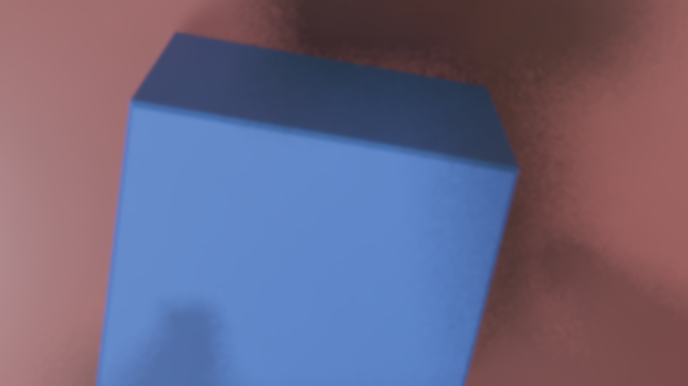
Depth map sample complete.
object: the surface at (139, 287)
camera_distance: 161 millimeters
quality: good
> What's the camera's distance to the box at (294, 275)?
160 millimeters
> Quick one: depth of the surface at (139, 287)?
161 millimeters
